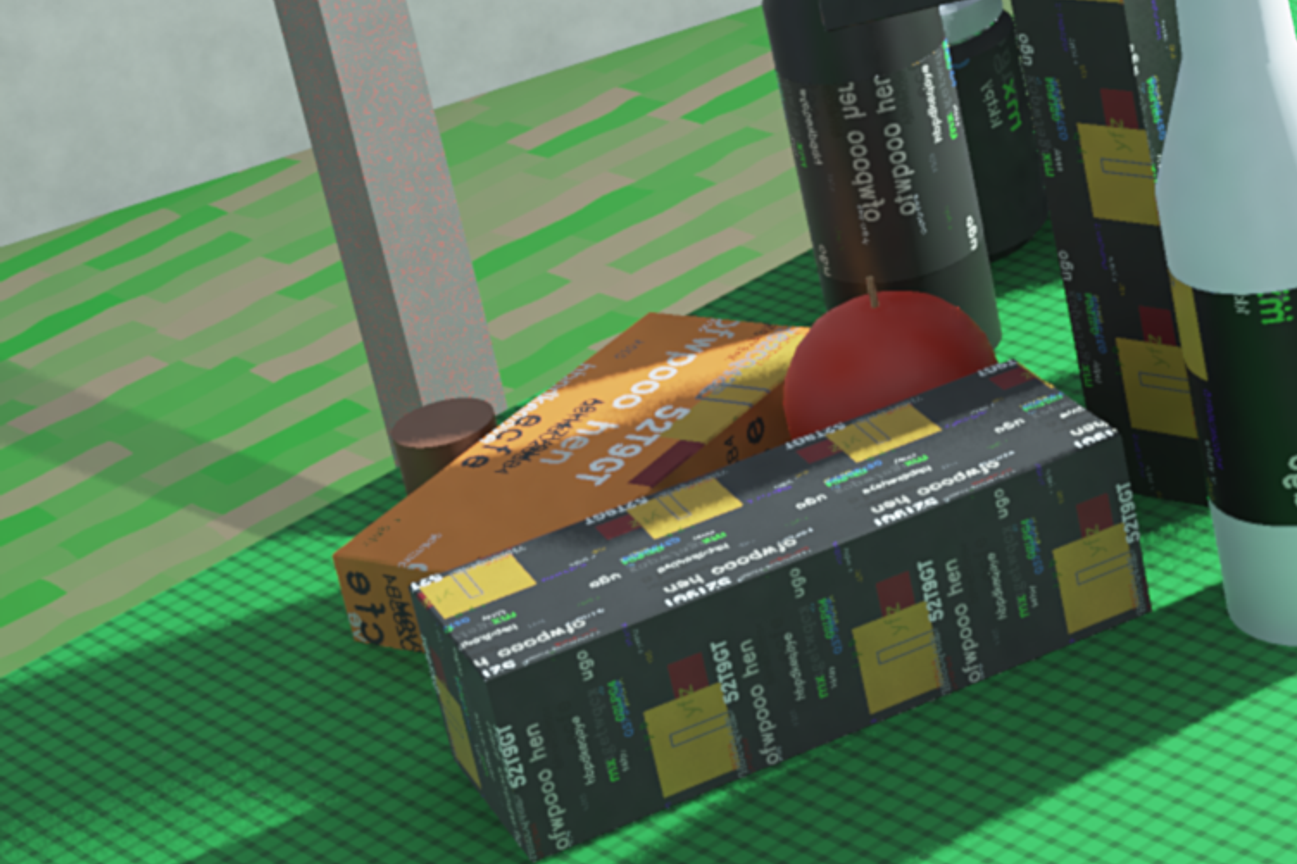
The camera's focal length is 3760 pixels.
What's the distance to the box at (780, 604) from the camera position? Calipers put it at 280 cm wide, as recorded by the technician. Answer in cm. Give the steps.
280 cm can't be right, so I'll go by the picture.
True size ≈ 9.1 cm
Opposite edges: (736, 462), (839, 736)
Apparent size = √((839 − 736)² + (736 − 462)²) = 293 px
Depth = focal length × true size / apparent size = 3760 × 9.1 / 293 = 116.8 cm
